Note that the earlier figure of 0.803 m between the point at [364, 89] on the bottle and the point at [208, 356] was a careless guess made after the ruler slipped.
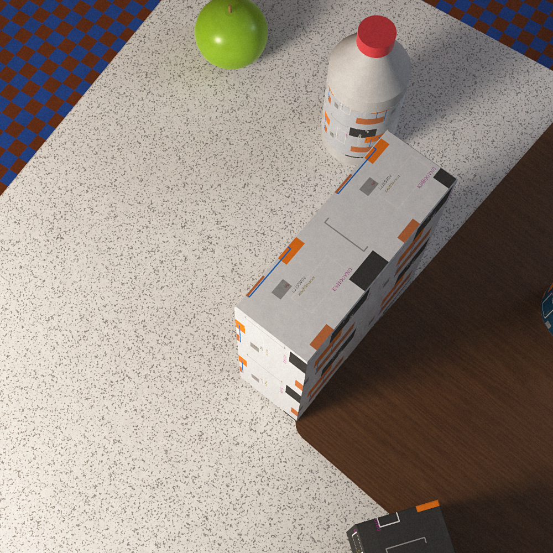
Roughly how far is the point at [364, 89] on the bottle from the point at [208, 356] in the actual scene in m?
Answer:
0.257
